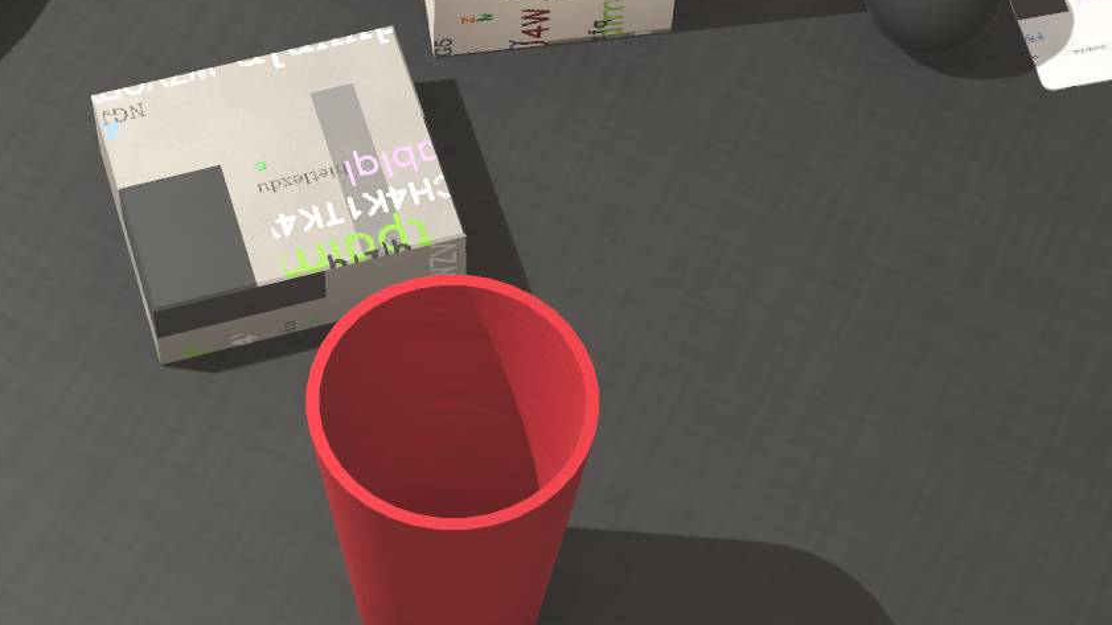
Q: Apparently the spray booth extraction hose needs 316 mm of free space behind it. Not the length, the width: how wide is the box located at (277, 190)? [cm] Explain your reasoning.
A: Depth ≈ 80.5 cm
Edges: (123, 231), (436, 153)
Span in the image = sqrt((436 - 123)^2 + (231 - 153)^2) = 323 px
Focal length ≈ 2980 px
True span = depth * span in the image / focal length = 80.5 * 323 / 2980 = 8.7 cm
